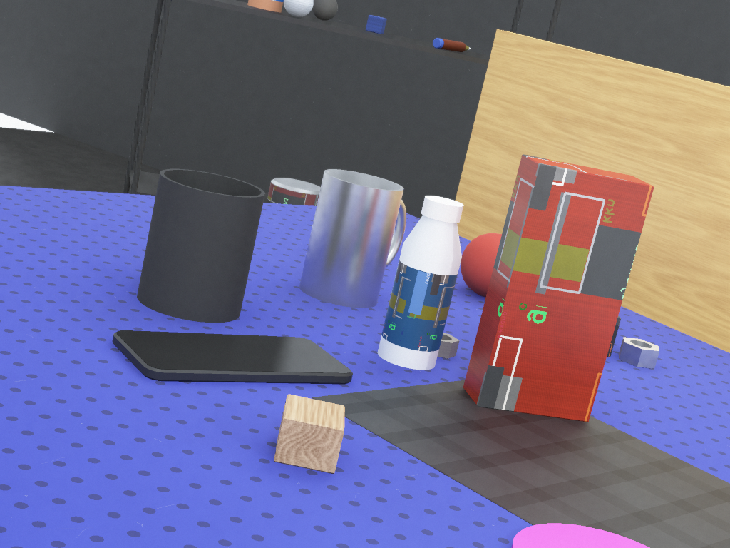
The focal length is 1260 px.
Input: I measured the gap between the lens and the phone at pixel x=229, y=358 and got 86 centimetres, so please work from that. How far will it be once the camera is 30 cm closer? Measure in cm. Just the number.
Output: 56
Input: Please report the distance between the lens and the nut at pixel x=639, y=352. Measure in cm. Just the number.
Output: 111.1
